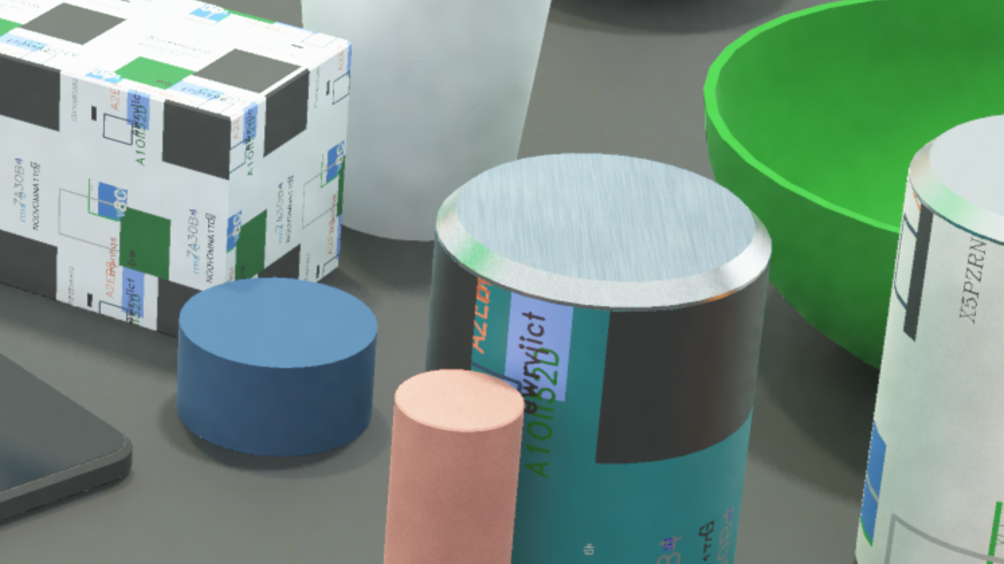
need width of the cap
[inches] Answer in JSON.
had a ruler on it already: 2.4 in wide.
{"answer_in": 2.4}
